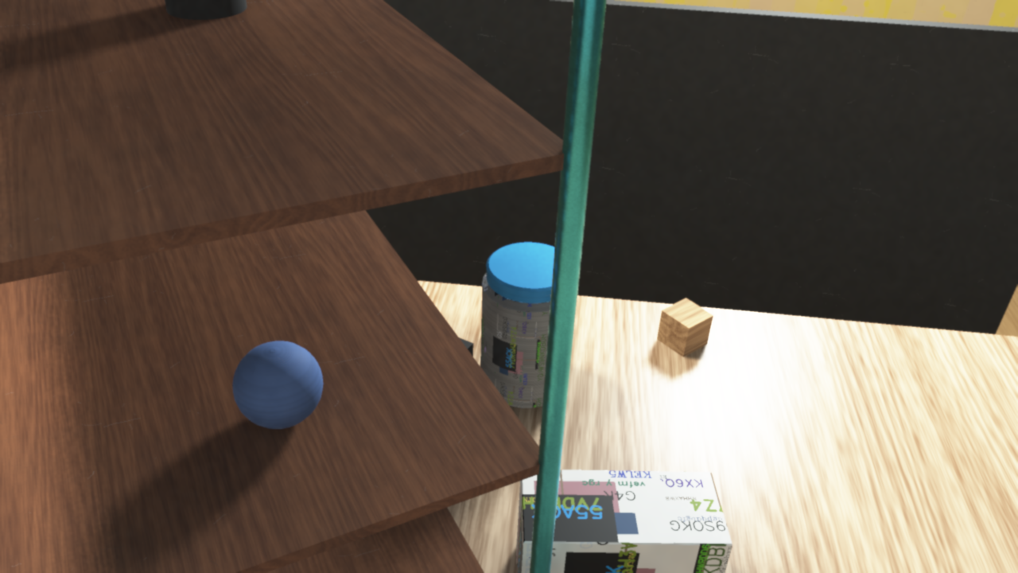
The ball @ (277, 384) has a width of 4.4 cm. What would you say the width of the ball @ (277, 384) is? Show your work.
Real size = 4.4 cm (your figure)
There's nothing to calculate: the width is 4.4 cm.
